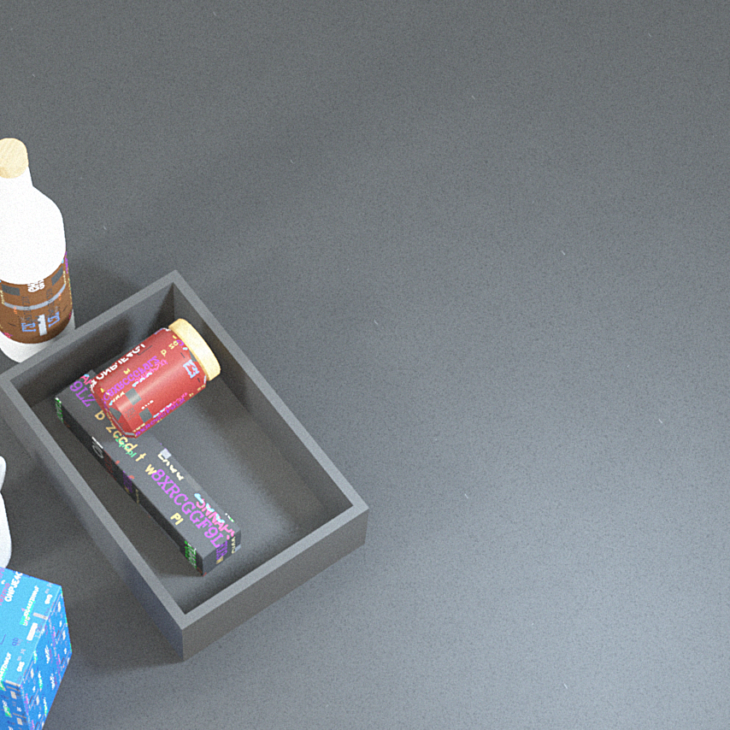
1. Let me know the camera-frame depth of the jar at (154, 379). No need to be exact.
Around 2 meters.
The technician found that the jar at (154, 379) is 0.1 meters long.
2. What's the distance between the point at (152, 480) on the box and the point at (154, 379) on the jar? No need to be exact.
Around 0.1 meters.
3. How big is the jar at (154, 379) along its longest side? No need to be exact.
0.1 meters.
